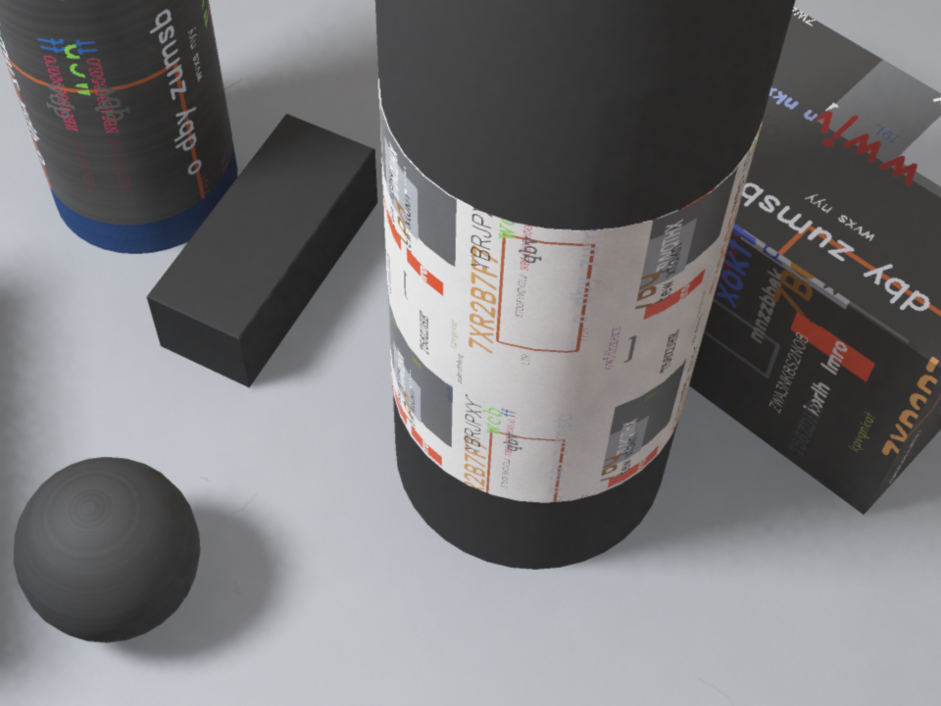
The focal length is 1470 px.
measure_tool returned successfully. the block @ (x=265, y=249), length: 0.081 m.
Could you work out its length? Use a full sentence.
The longest visible dimension of the block @ (x=265, y=249) is 0.081 m.
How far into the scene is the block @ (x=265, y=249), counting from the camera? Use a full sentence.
The camera sees the block @ (x=265, y=249) at a depth of 0.419 m.
